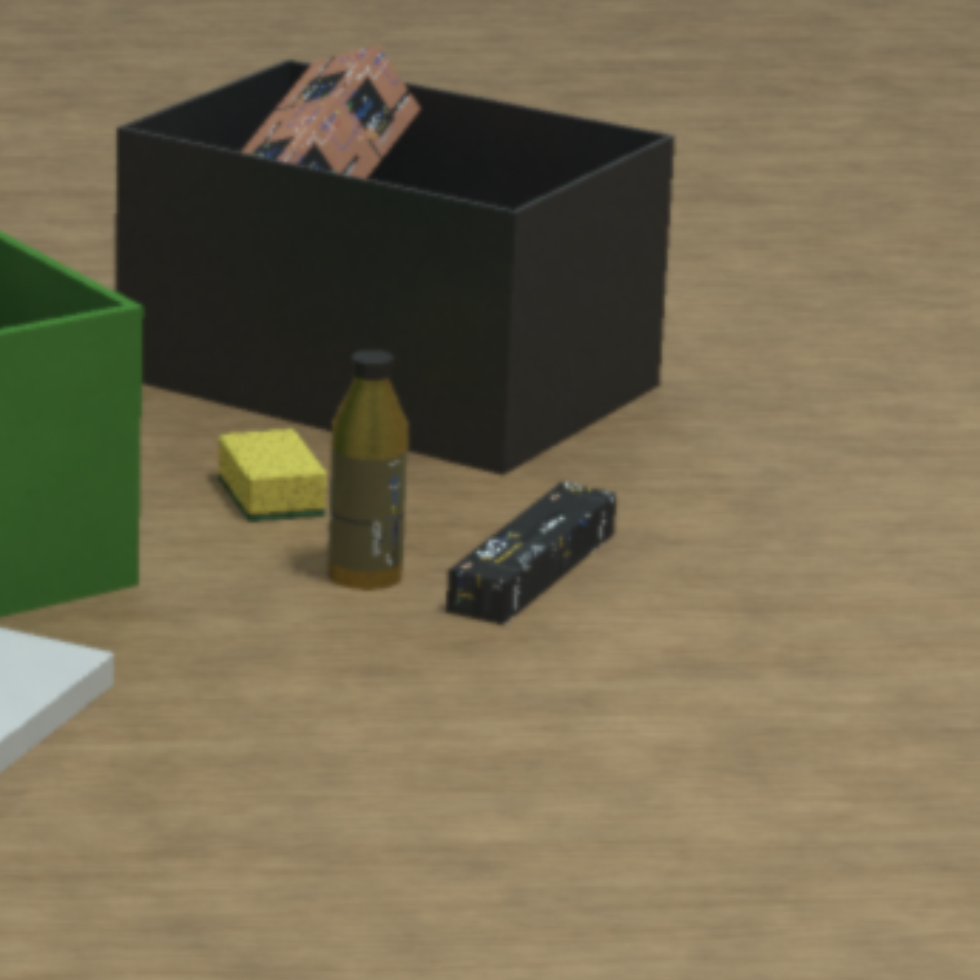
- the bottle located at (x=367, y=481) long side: 0.18 metres
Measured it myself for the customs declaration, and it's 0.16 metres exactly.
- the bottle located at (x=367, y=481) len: 0.16 metres
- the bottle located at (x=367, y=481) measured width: 0.05 metres
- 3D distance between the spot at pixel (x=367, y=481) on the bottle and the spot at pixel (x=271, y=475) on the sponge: 0.14 metres
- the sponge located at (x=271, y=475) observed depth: 2.87 metres
